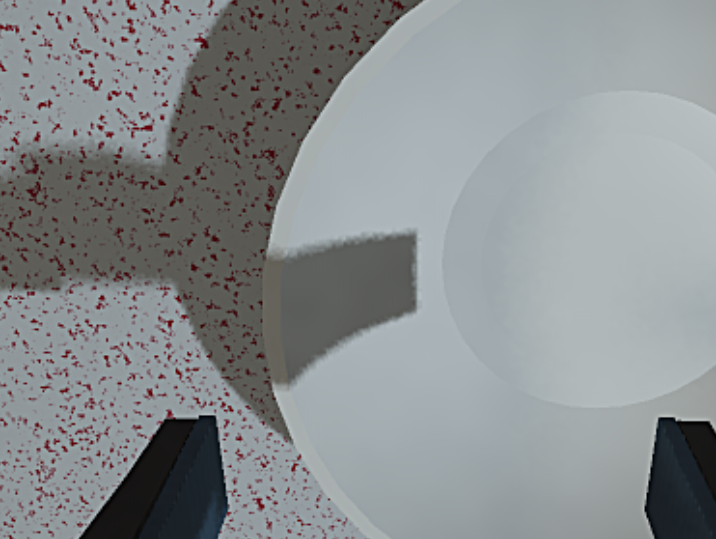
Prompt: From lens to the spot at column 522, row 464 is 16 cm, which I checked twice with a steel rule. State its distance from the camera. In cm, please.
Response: The depth is 16 cm.

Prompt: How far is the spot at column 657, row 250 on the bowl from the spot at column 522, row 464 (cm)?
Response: It comes to 5 cm.

